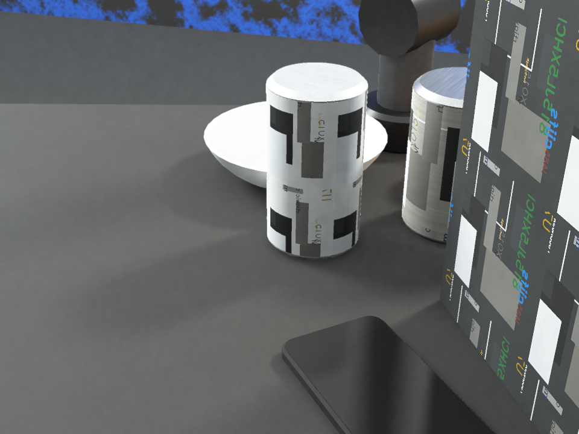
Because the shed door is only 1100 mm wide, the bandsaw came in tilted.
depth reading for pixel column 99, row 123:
770 mm.
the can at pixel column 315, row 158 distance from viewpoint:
523 mm.
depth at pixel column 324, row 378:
446 mm.
